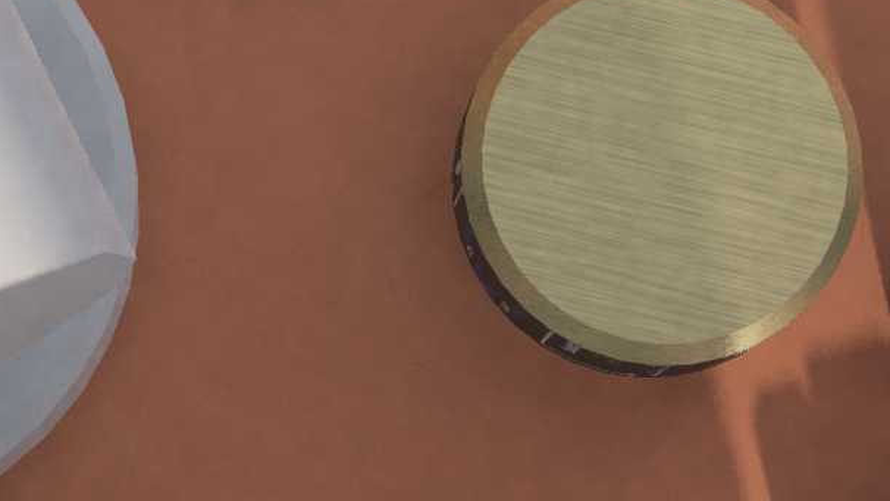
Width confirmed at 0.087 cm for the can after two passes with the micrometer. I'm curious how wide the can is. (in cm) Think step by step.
0.087 cm can't be right, so I'll go by the picture.
Distance from the camera ~ 63.2 cm
Endpoints: (480, 280), (829, 62)
Apparent size = sqrt((829 - 480)**2 + (280 - 62)**2) = 411 px
Focal length ~ 2970 px
Physical size = distance from the camera * apparent size / focal length = 63.2 * 411 / 2970 = 8.7 cm
